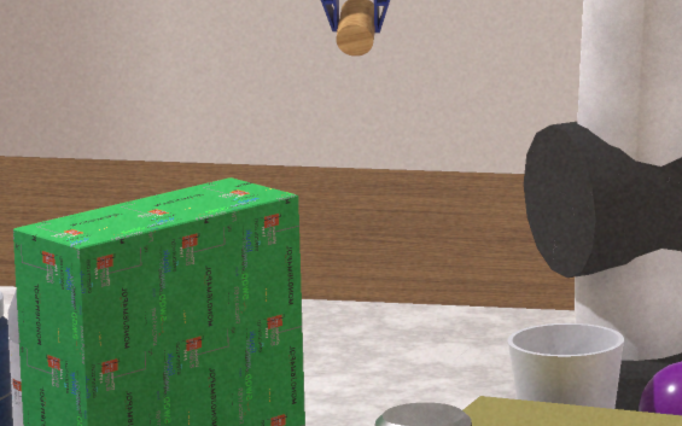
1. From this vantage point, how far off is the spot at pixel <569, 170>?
8.1 ft.
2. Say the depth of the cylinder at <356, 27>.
9.4 ft.
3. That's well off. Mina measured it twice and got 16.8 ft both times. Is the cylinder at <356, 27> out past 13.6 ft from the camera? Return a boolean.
True
